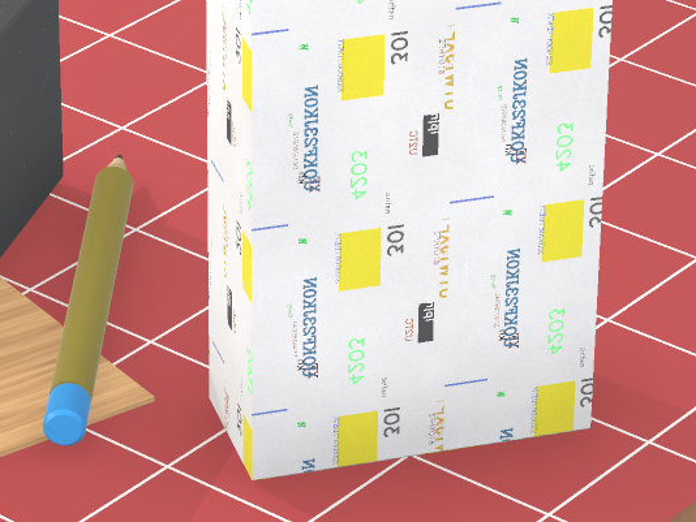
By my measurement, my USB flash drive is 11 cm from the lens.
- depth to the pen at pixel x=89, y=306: 98.3 cm.
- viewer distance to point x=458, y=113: 89.9 cm.
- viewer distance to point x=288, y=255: 90.5 cm.
